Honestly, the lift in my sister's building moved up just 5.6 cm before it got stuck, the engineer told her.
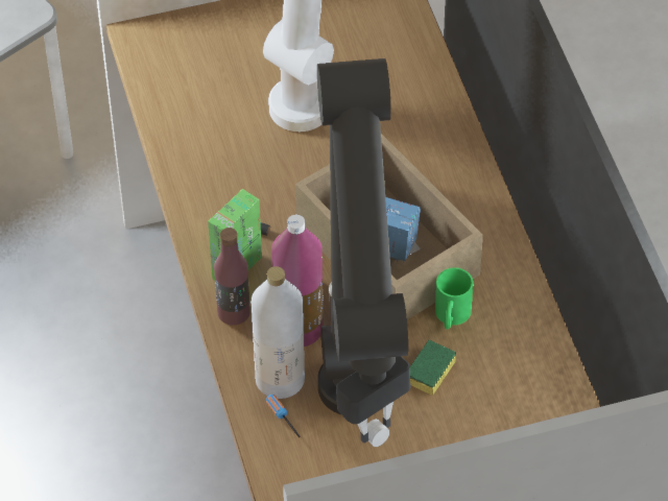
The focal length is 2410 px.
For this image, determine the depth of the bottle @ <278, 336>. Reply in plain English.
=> It's roughly 413 cm from the lens.
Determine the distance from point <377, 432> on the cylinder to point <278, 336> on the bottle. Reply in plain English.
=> ~41 cm
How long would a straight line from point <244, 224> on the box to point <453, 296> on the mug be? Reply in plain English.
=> Looks like 40 cm.
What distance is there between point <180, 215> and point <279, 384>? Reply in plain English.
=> About 46 cm apart.
